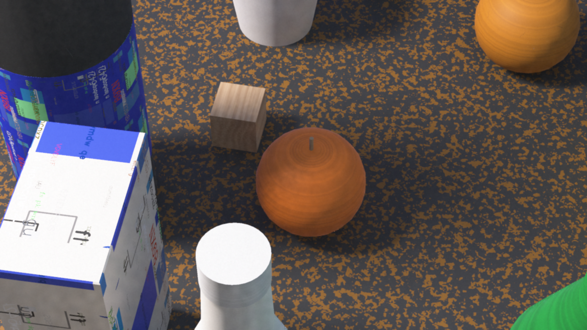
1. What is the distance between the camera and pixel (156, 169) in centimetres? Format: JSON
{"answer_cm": 80}
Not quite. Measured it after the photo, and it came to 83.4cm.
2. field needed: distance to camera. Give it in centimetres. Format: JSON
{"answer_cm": 83.4}
